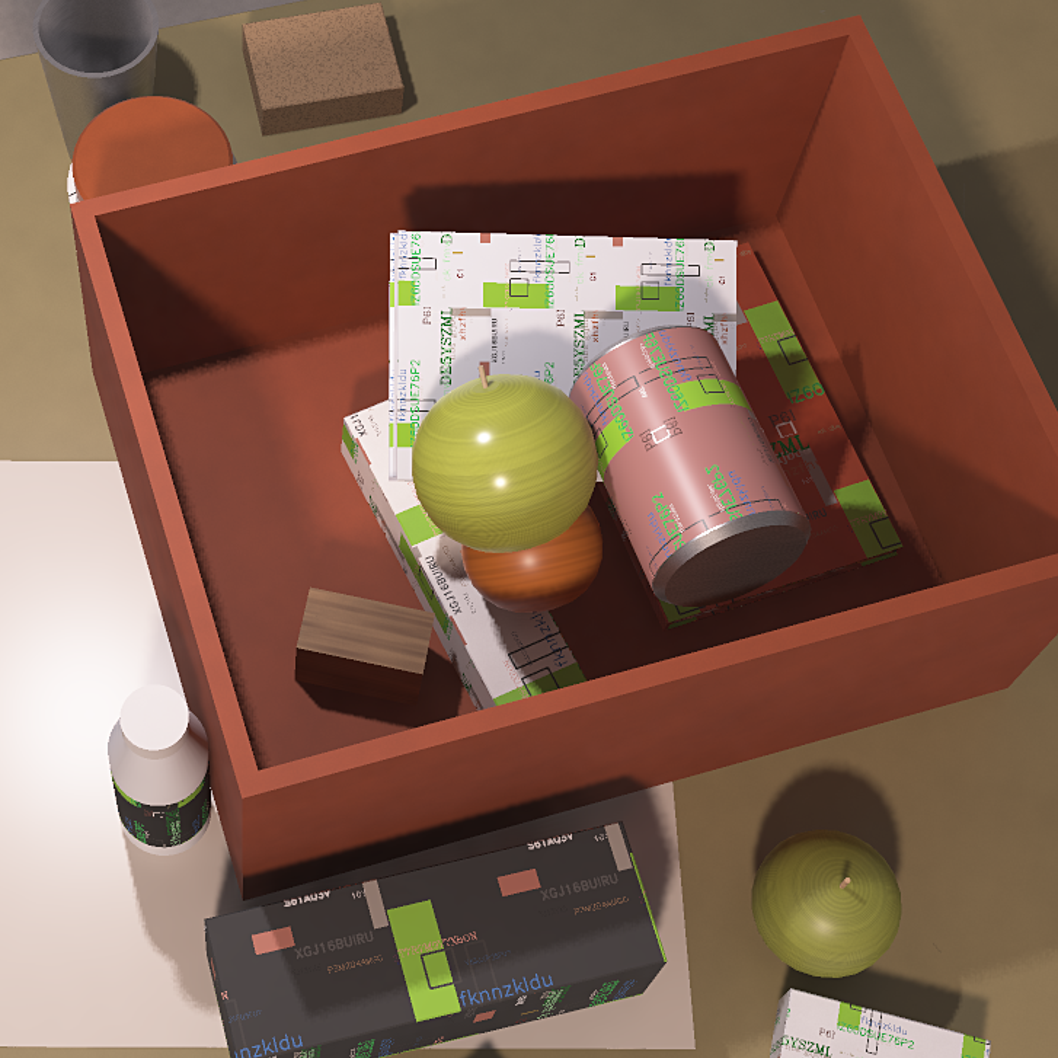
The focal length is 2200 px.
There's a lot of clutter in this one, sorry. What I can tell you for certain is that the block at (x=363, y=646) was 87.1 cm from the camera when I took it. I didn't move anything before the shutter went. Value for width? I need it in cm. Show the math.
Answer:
Depth = 87.1 cm (your figure)
Endpoints: (301, 633), (426, 659)
Apparent size = √((426 − 301)² + (659 − 633)²) = 128 px
Physical size = depth × apparent size / focal length = 87.1 × 128 / 2200 = 5.1 cm
